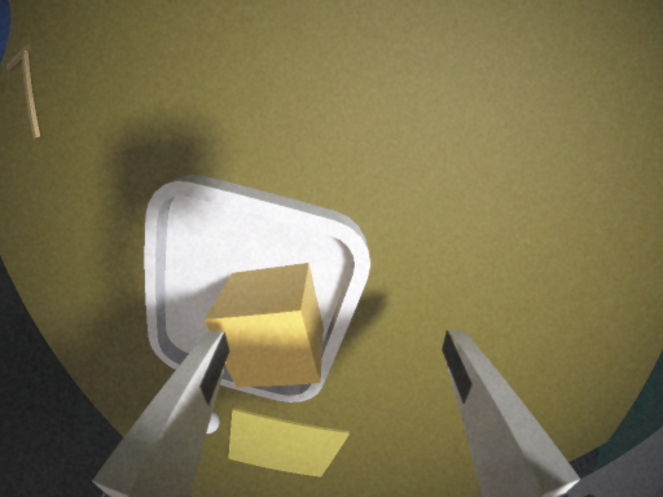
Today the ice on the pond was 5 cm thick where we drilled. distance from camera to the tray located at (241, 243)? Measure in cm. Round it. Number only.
17

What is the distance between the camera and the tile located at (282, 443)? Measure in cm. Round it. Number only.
25

